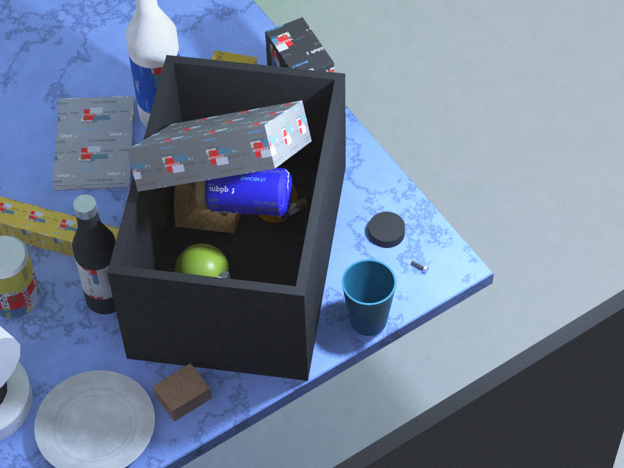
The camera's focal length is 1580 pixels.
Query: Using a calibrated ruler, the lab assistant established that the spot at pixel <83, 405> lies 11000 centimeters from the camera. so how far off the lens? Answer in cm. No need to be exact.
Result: That 11000 centimeters doesn't fit this picture. I'd estimate 220 centimeters.
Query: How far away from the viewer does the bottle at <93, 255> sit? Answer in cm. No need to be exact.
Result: about 217 centimeters
